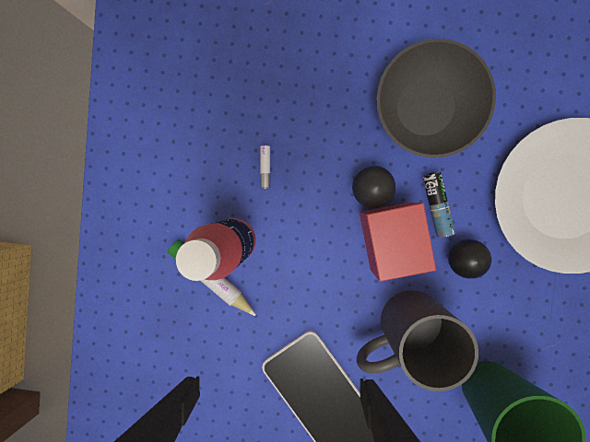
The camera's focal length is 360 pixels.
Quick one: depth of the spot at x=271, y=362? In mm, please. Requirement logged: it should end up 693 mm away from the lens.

395 mm.

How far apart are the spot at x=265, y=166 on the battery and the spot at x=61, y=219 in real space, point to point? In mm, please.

1266 mm.

